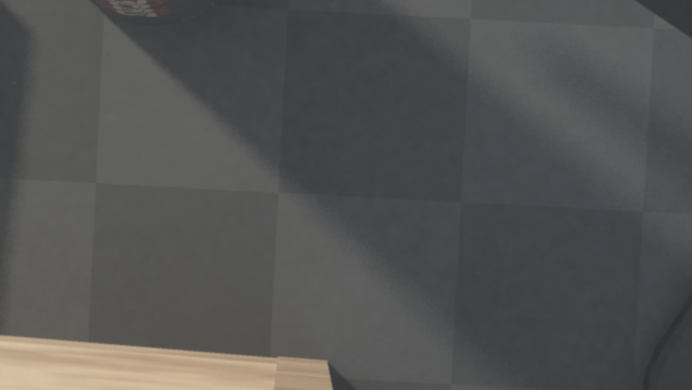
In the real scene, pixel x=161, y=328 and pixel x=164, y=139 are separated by 5 cm, point to point.
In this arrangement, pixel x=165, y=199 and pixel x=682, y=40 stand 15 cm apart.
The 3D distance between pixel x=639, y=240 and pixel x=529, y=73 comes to 6 cm.
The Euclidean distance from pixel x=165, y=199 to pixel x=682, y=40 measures 15 cm.
